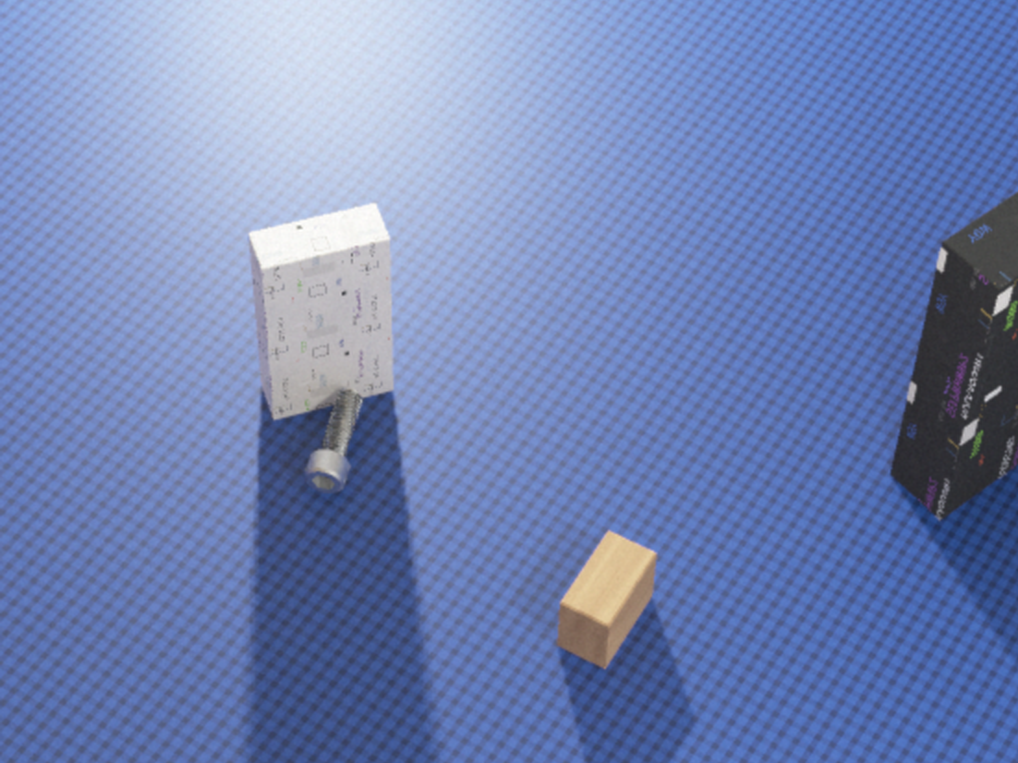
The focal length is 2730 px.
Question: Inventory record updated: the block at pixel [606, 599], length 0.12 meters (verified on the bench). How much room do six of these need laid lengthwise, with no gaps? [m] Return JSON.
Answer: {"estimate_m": 0.72}

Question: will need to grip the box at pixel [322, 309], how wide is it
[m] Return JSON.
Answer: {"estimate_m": 0.14}

